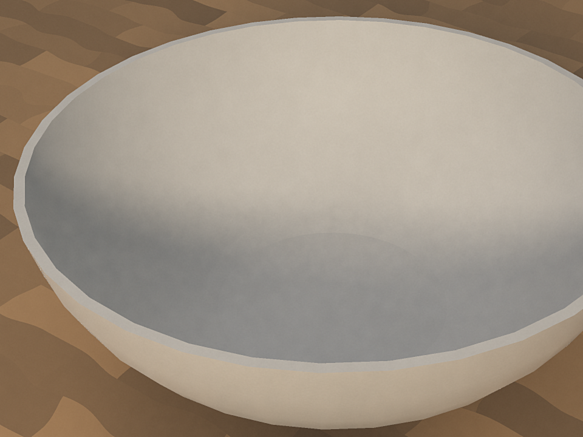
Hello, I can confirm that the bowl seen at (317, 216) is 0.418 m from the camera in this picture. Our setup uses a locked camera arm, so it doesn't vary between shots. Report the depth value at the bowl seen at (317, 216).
0.418 m
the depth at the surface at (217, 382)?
0.271 m
